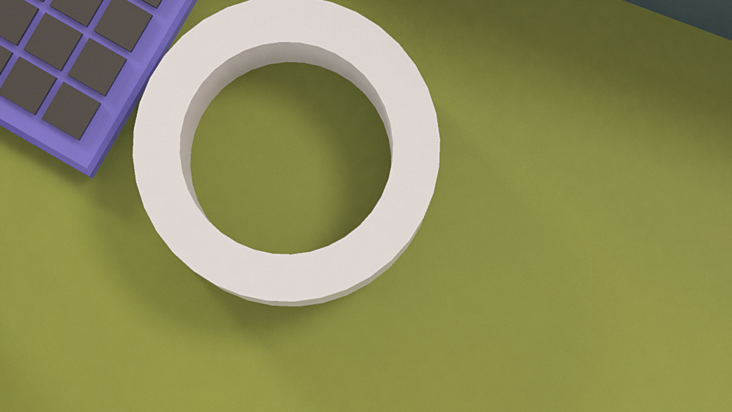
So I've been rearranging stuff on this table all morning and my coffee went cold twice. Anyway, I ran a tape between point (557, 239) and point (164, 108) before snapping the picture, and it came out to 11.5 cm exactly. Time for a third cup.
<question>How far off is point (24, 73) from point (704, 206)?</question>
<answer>~18.9 cm.</answer>
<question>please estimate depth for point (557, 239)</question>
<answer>~59.1 cm.</answer>
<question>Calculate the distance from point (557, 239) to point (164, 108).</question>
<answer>11.5 cm.</answer>
